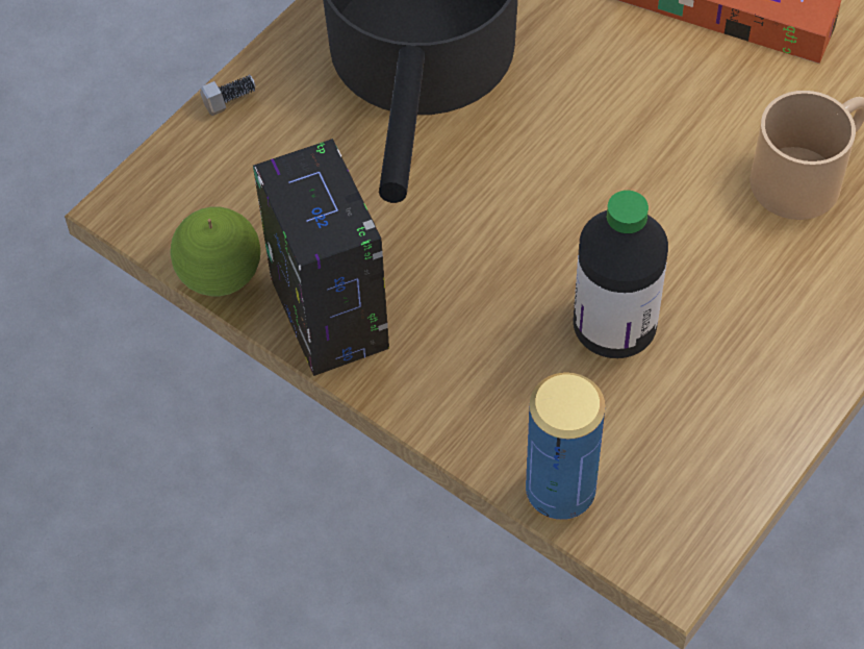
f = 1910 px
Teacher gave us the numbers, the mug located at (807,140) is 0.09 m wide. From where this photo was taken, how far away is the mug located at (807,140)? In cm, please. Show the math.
Actual size ≈ 9.0 cm (given)
Opposite edges: (759, 135), (846, 165)
Size in pixels = √((846 - 759)² + (165 - 135)²) = 92 px
Depth = focal length · actual size / size in pixels = 1910 · 9.0 / 92 = 186.8 cm
